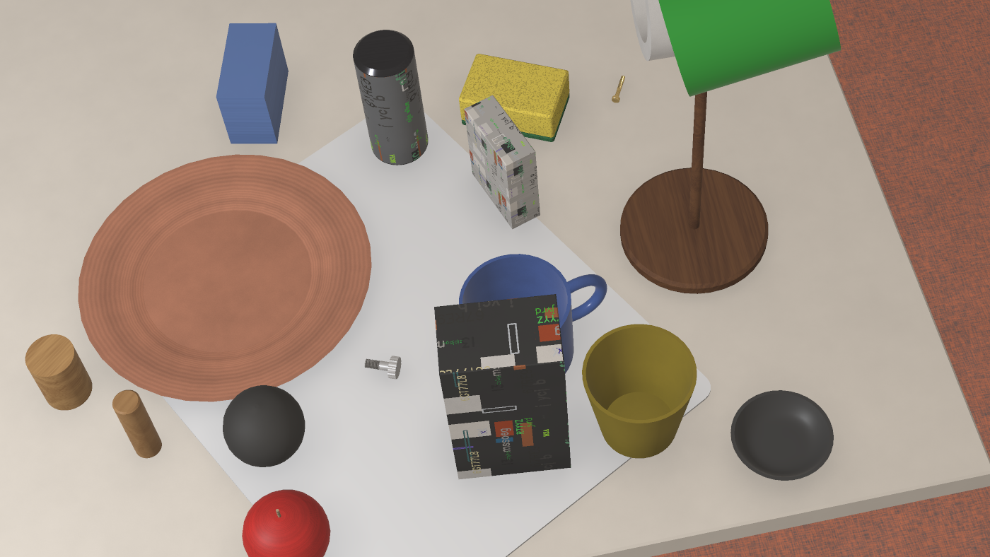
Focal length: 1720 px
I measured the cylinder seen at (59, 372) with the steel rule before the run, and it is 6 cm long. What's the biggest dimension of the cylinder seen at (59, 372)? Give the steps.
Real size = 6.0 cm, as given
No estimate is needed, so the answer is 6.0 cm.
